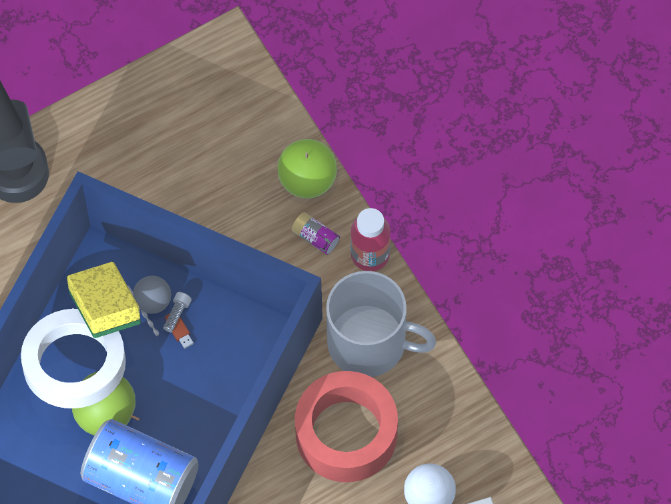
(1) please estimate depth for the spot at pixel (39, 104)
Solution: 4.43m
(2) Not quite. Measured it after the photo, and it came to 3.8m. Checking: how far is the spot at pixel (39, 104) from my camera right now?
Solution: 3.8m
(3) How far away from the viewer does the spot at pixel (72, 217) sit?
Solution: 3.02m
